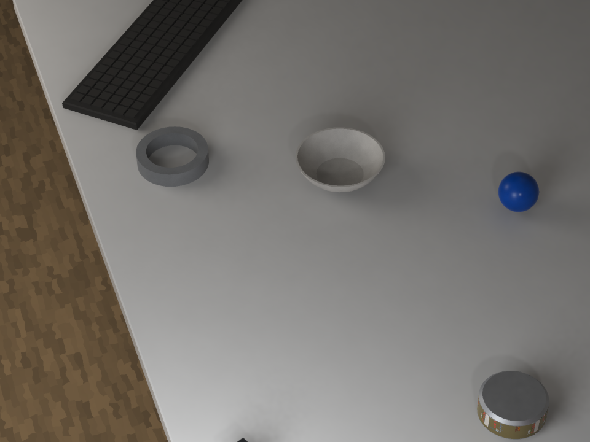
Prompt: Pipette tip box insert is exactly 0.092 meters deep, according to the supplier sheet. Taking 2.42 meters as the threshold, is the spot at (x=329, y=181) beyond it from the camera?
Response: No

